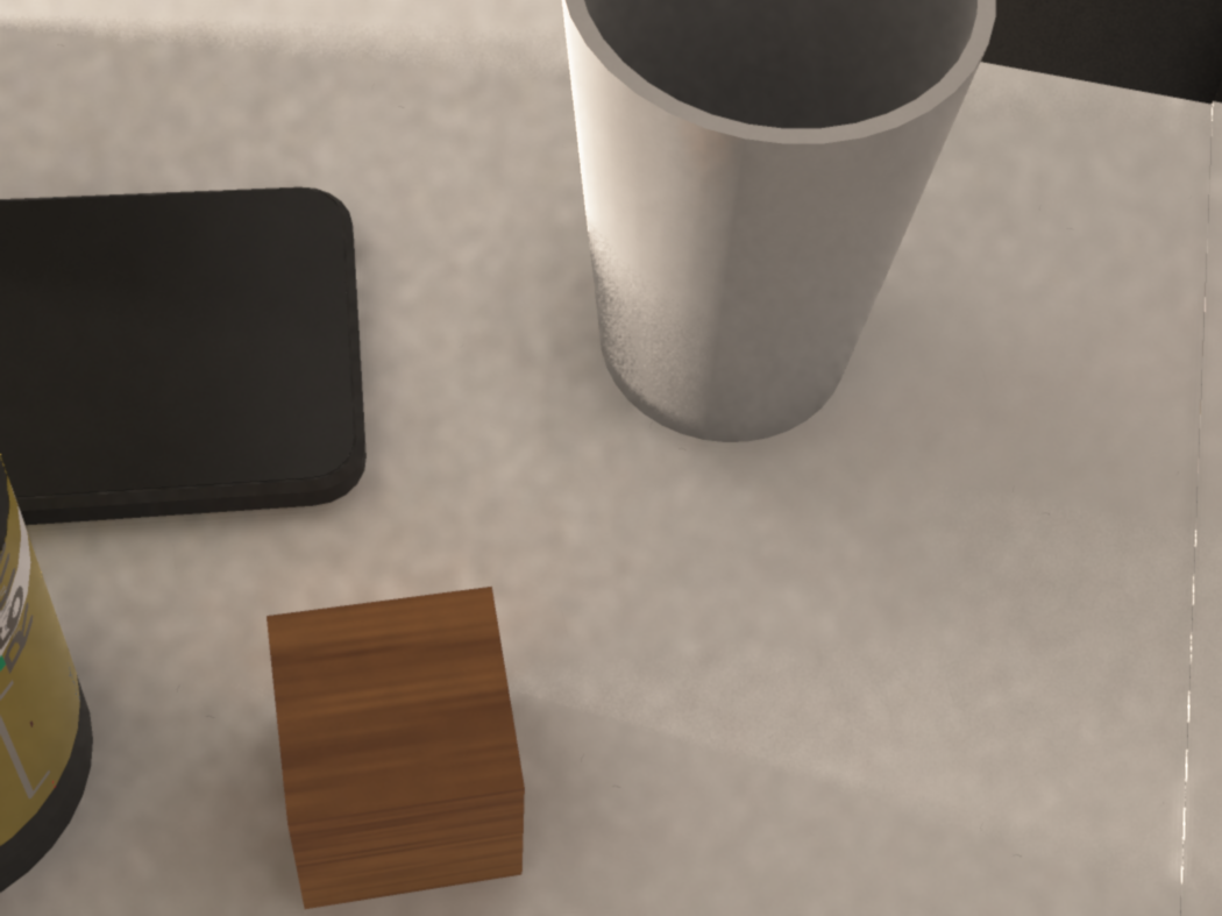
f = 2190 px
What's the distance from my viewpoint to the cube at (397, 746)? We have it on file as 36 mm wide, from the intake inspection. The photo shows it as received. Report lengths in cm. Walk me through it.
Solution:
Actual size ≈ 3.6 cm (as stated)
Opposite edges: (282, 763), (515, 729)
Apparent size = sqrt((515 - 282)^2 + (763 - 729)^2) = 235 px
Depth = focal length * actual size / apparent size = 2190 * 3.6 / 235 = 33.5 cm
